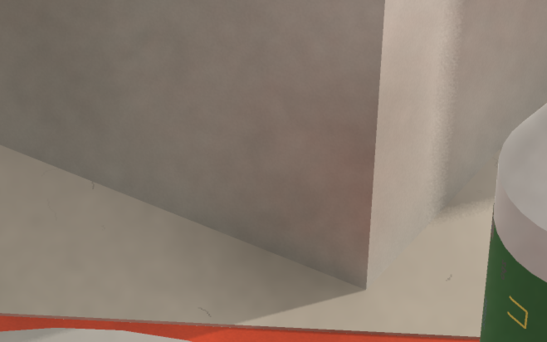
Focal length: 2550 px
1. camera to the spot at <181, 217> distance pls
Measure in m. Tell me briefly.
Approximately 0.788m.
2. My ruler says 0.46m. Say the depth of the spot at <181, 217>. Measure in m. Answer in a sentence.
The stated value is 0.46m.
